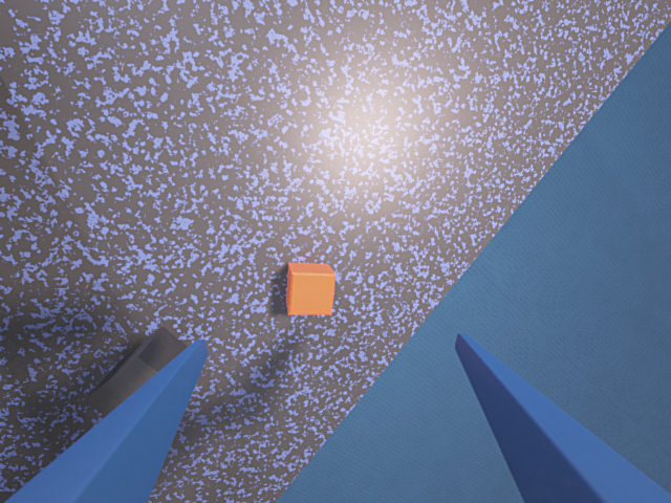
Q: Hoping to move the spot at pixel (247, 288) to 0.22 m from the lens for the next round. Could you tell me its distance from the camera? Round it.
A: The spot at pixel (247, 288) sits about 0.23 m away.
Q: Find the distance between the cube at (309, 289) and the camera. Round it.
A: Its depth is about 0.2 m.
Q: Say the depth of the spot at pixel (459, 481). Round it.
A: The depth is 1.72 m.
